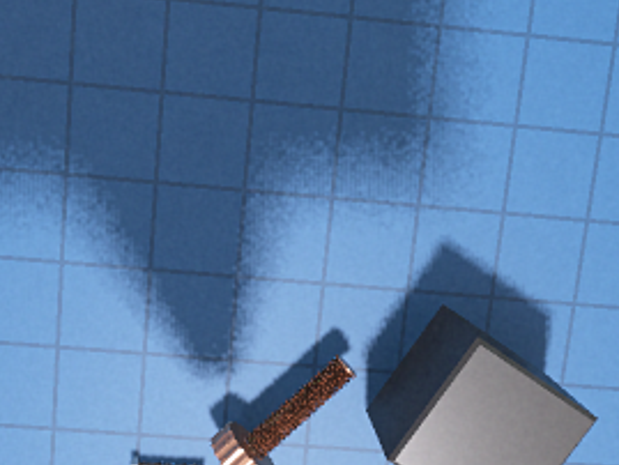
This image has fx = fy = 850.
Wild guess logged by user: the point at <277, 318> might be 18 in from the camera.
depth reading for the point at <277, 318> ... 9 in.
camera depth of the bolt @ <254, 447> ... 9 in.
